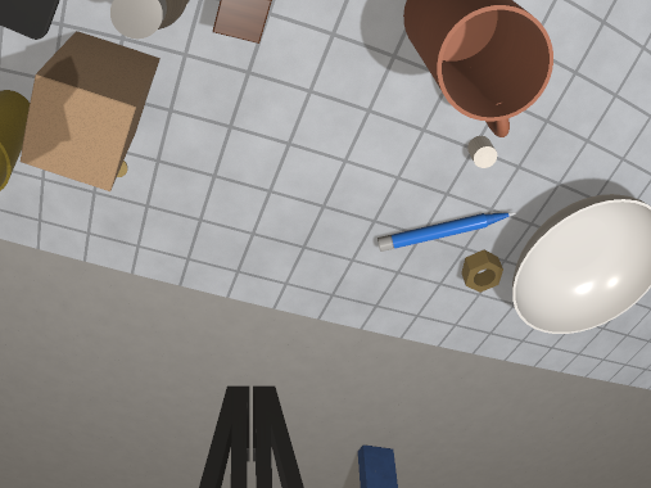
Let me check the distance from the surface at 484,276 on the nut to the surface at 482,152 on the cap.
About 6.6 inches.
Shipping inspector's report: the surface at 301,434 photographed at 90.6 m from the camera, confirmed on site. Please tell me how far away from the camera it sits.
I think there's been a mix-up: it looks like 90.6 inches, not 90.6 m.
